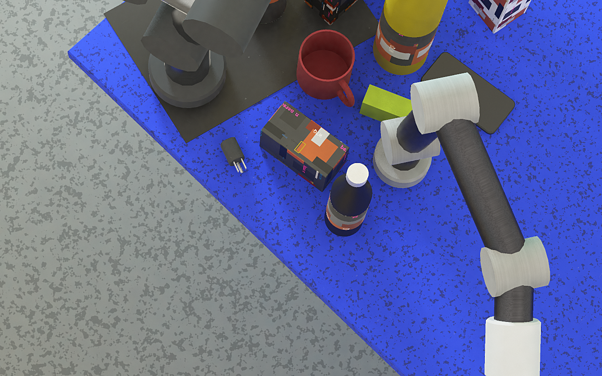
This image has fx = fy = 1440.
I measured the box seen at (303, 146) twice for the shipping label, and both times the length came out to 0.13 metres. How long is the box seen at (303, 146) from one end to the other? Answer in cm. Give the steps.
True size ≈ 13.0 cm, as given
There's nothing to calculate: the length is 13.0 cm.
